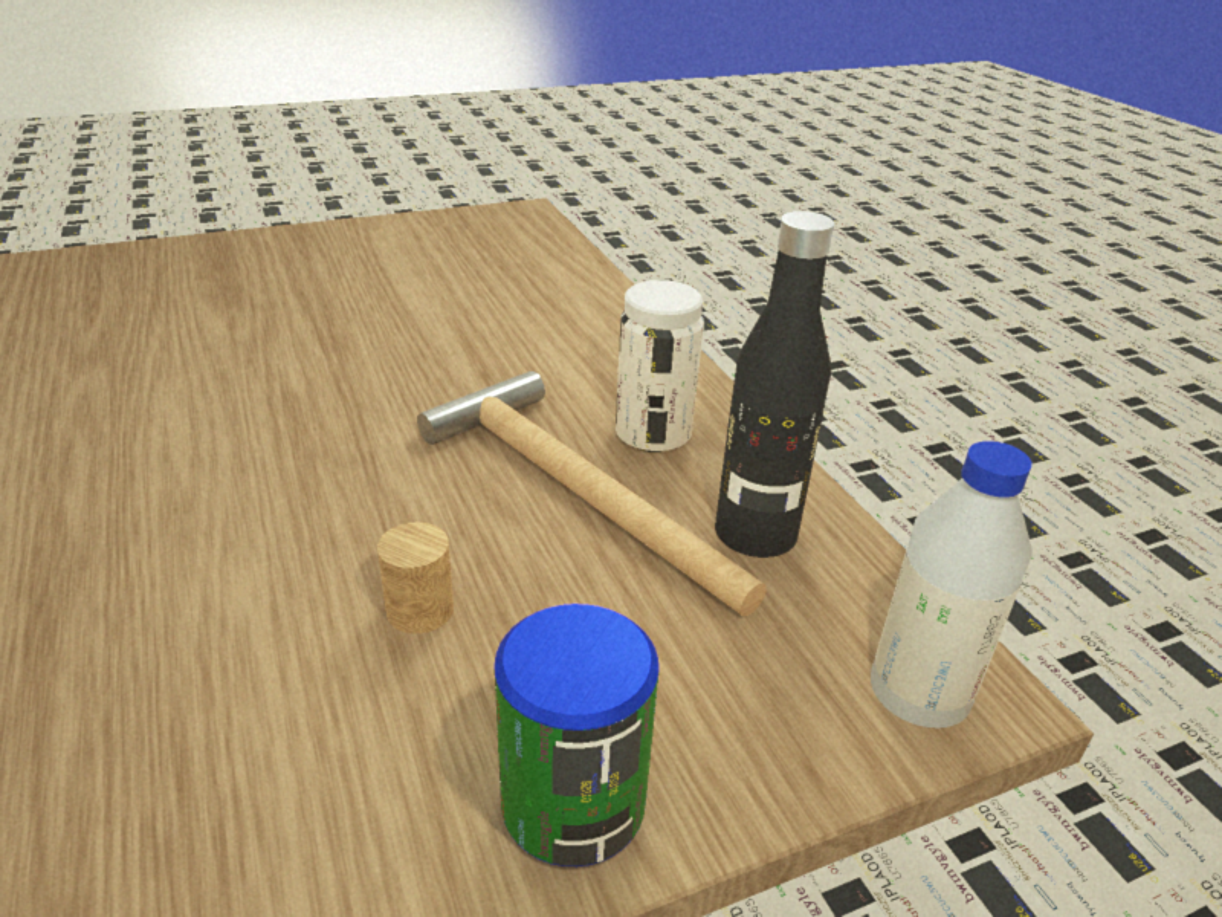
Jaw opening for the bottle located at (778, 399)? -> 2.3 inches
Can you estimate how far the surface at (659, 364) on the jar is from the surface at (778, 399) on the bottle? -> 5.6 inches
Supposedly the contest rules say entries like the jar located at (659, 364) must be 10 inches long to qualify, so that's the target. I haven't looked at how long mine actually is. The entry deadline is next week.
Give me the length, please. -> 5.3 inches
